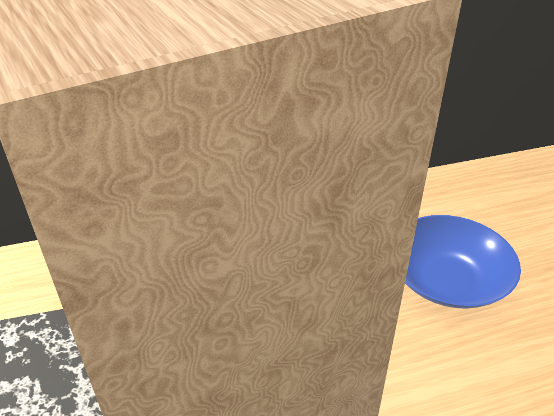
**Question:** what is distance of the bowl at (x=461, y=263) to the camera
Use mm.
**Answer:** ~868 millimeters

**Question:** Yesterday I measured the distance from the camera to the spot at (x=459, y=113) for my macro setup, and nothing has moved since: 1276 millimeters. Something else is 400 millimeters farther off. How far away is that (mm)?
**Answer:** 1676 millimeters

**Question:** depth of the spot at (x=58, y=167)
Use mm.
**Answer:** ~262 millimeters

